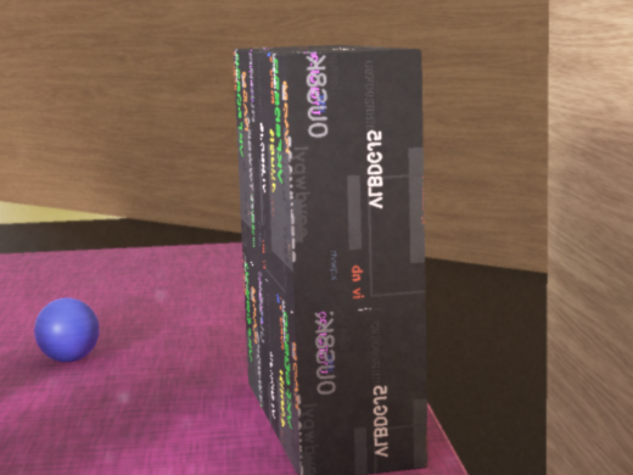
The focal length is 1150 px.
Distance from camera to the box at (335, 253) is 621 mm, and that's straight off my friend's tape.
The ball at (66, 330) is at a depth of 861 mm.
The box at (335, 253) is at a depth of 621 mm.
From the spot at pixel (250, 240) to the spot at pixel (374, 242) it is 157 mm.
